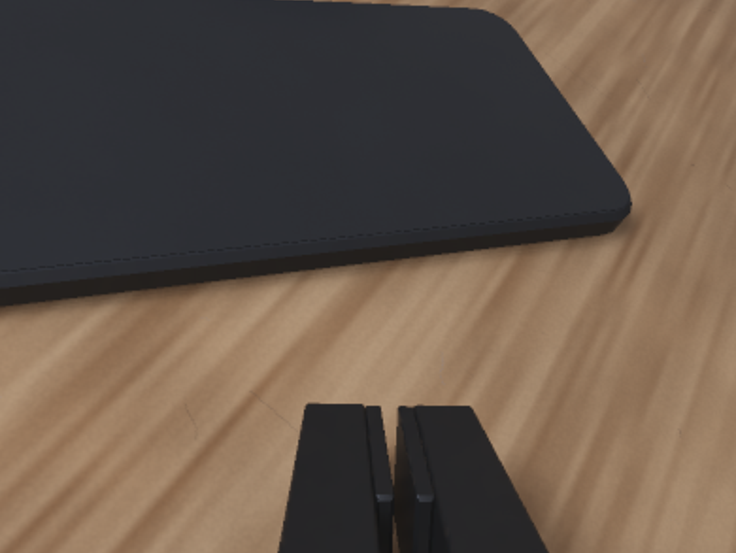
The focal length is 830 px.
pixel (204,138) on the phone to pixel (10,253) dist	4.6 cm
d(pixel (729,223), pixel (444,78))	8.5 cm
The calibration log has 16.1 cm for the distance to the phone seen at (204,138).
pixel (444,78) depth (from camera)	20.2 cm
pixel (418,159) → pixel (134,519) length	9.7 cm
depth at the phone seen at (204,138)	16.1 cm
